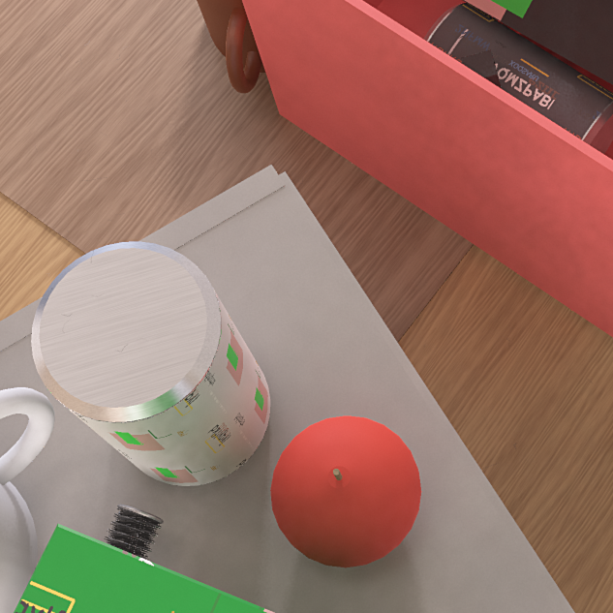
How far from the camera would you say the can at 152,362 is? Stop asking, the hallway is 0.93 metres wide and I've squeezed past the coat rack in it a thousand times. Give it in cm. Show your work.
True size ≈ 6.4 cm
Opposite edges: (97, 433), (215, 292)
Size in the image = √((215 - 97)² + (433 - 292)²) = 184 px
Focal length ≈ 1380 px
Distance from the camera = focal length × true size / size in the image = 1380 × 6.4 / 184 = 48.0 cm
